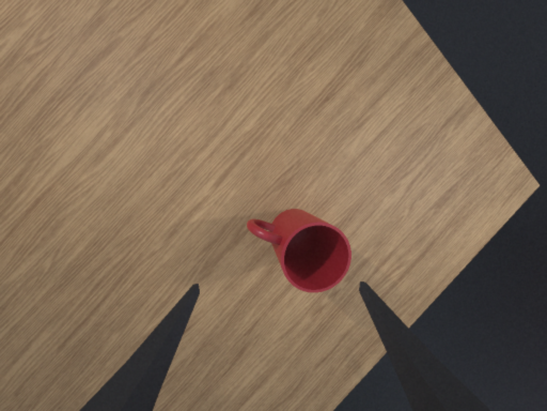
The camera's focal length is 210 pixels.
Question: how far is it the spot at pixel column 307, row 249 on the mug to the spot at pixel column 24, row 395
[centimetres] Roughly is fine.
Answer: I'd say 43 centimetres.

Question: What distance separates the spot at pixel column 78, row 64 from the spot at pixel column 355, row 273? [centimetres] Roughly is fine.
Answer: About 45 centimetres.

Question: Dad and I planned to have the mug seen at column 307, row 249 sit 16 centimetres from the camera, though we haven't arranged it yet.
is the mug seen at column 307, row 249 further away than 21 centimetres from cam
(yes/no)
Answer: yes

